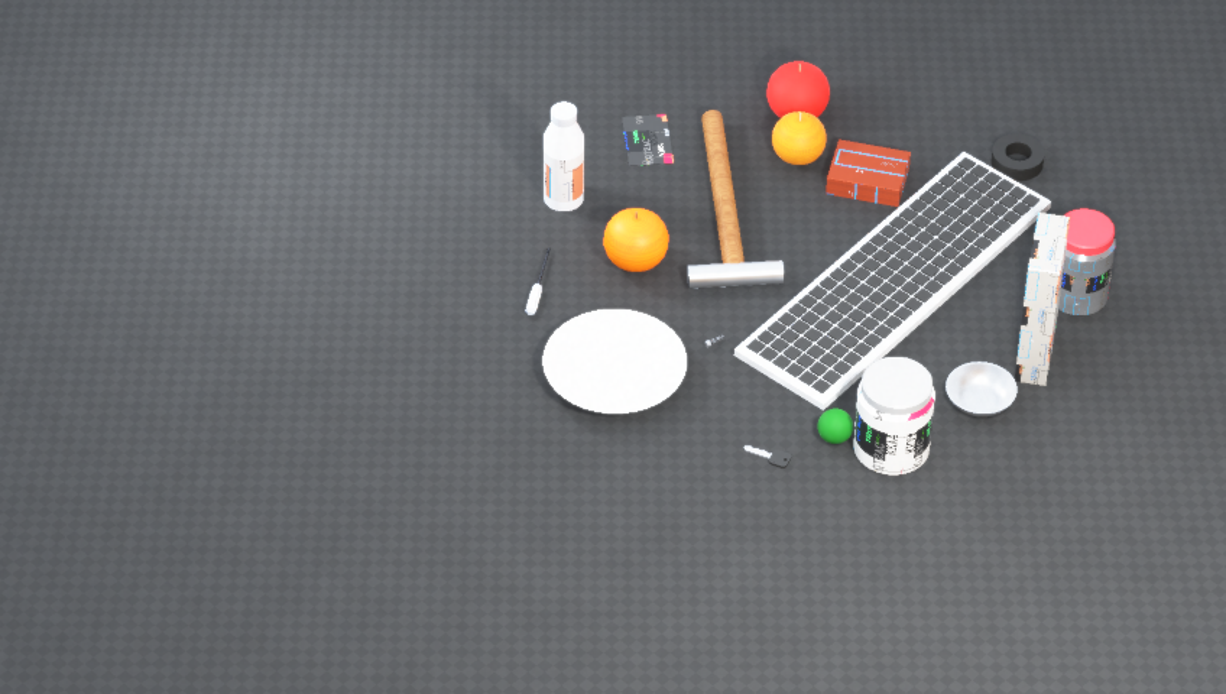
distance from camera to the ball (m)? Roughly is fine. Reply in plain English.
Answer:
Maybe 4.5 m.
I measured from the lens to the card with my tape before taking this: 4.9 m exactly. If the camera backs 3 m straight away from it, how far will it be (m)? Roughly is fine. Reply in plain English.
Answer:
It works out to 7.9 m.
